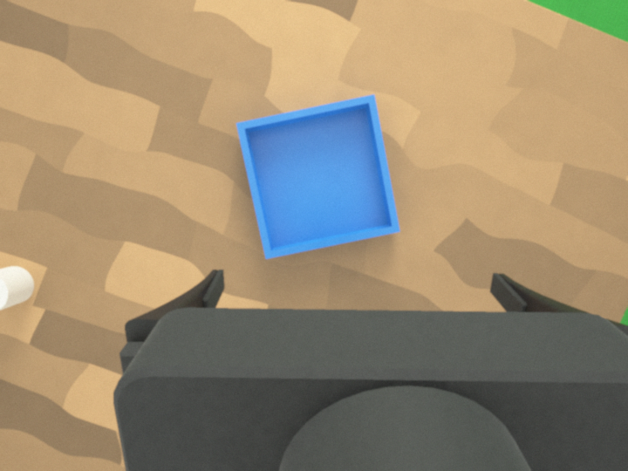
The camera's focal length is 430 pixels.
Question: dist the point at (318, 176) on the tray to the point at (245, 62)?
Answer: Approx. 10.7 cm.

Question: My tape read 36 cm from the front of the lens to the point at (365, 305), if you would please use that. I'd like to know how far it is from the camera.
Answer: 36 cm.

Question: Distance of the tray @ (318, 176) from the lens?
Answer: Approx. 34.6 cm.

